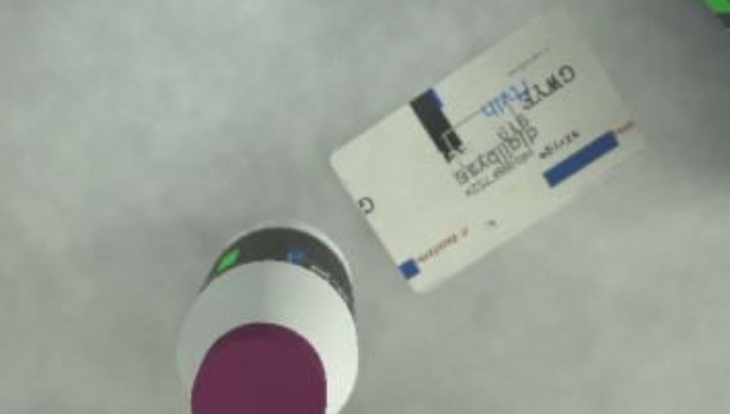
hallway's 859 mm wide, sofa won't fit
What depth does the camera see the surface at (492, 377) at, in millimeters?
Measured from the camera, the surface at (492, 377) is 338 mm away.
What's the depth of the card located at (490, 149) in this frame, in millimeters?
The distance between the lens and the card located at (490, 149) is 325 mm.
